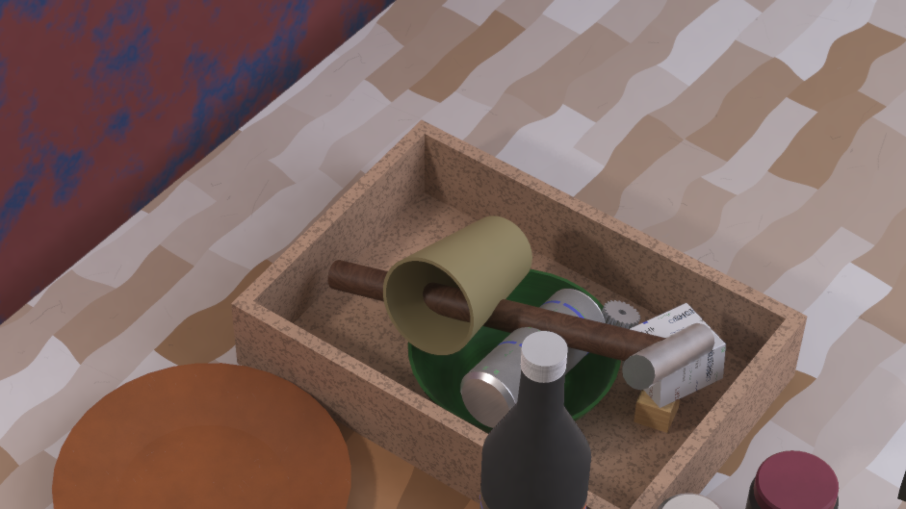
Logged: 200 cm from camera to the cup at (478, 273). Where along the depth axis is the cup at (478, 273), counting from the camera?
Using the given value, 200 cm.
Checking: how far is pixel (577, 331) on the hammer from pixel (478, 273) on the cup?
It comes to 10 cm.
